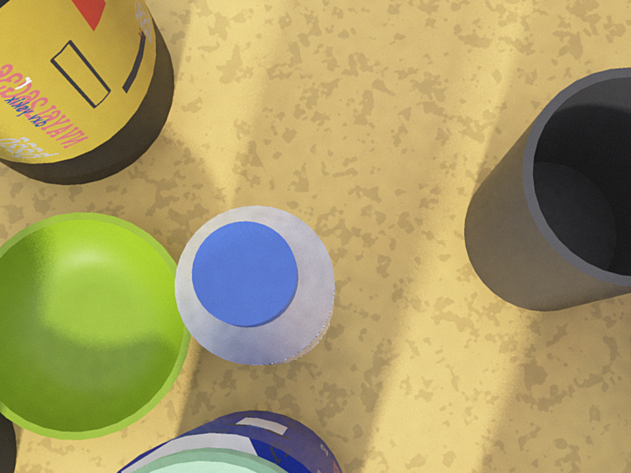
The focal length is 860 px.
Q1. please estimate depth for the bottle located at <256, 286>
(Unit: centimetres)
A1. Roughly 24.5 centimeters.

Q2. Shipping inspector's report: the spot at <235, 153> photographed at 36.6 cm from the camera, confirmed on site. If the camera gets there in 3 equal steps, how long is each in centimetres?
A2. That would be 12.2 centimeters.

